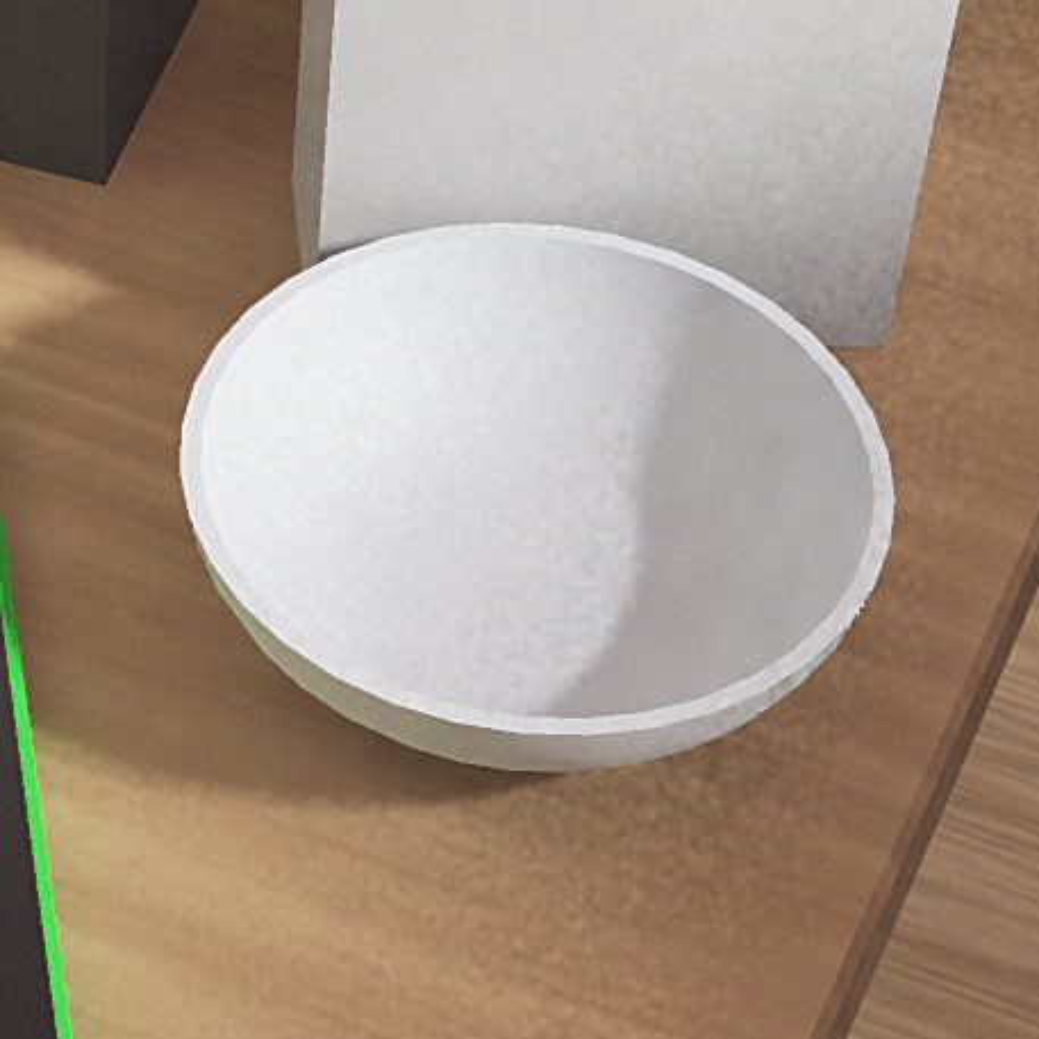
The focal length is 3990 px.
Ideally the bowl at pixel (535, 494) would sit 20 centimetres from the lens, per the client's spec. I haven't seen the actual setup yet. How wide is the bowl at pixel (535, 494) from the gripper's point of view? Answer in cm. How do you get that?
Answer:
Distance ≈ 58.4 cm
Opposite edges: (182, 480), (892, 515)
Size in pixels = √((892 − 182)² + (515 − 480)²) = 711 px
True size = distance × size in pixels ÷ focal length = 58.4 × 711 ÷ 3990 = 10.4 cm
